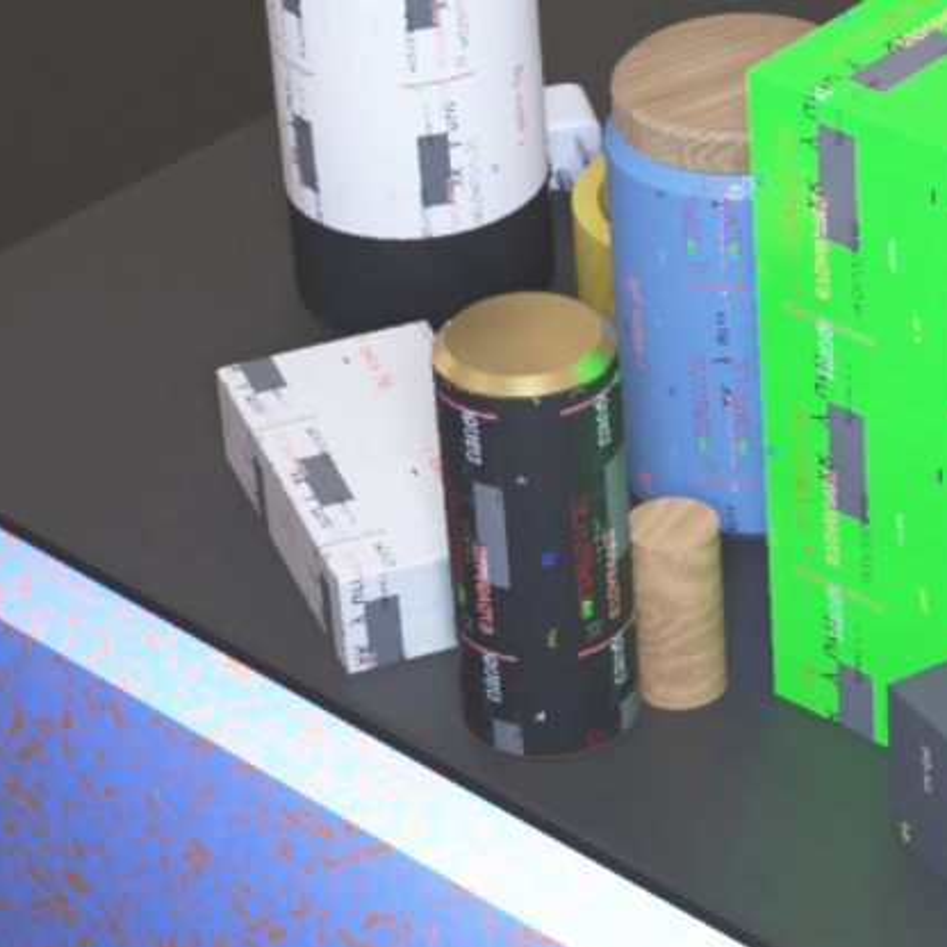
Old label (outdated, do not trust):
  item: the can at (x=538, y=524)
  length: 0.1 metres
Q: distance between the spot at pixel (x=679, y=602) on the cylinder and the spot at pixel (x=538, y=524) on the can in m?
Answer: 0.07
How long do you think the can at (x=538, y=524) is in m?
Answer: 0.14
